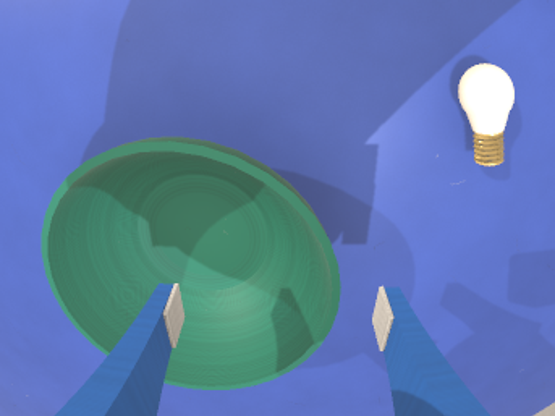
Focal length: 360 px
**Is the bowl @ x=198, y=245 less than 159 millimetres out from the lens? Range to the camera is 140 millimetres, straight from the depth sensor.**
yes

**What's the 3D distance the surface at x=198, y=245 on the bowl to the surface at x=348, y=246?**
60 millimetres

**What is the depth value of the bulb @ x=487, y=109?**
100 millimetres

